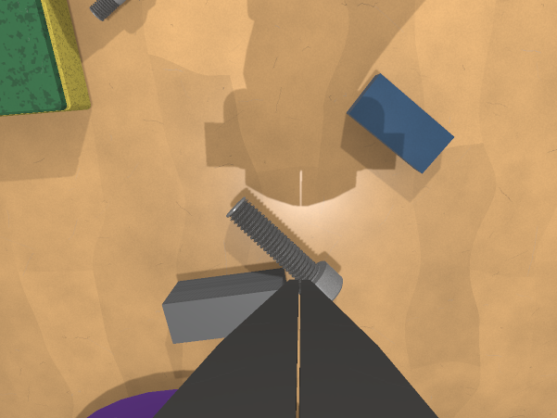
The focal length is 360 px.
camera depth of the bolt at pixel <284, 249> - 20.2 cm
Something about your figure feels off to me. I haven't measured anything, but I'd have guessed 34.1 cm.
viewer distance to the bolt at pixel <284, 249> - 20.2 cm
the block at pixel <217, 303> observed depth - 20.3 cm
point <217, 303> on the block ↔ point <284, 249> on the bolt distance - 4.8 cm
